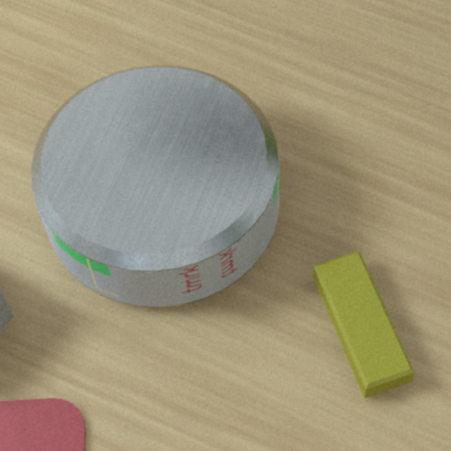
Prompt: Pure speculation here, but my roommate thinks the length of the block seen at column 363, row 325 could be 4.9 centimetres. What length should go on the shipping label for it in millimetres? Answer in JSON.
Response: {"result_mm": 50}

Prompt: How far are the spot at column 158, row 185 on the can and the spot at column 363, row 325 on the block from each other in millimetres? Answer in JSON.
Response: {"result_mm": 84}

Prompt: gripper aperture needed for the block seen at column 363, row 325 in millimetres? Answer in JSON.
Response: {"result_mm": 18}

